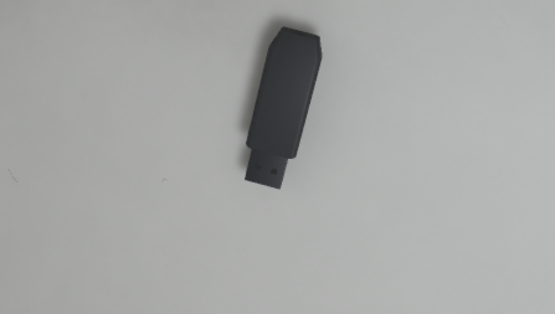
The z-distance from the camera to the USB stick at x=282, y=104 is 9 in.
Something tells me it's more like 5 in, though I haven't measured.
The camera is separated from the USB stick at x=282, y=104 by 9 in.
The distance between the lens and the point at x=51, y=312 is 11 in.
